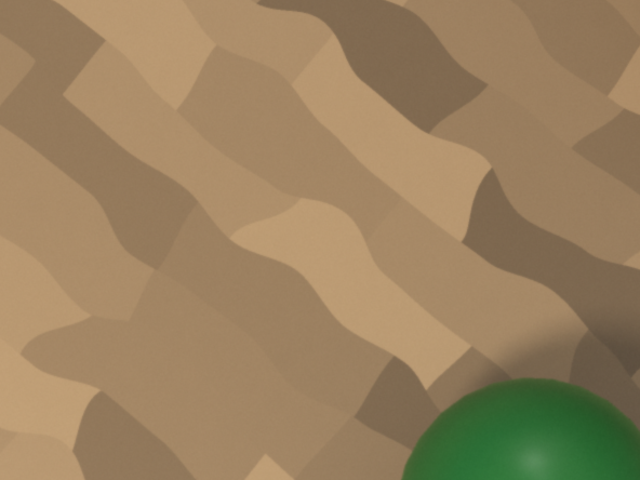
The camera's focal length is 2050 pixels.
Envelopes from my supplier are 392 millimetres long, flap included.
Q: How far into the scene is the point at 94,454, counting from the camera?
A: 318 millimetres.
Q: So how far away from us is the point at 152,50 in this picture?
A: 330 millimetres.
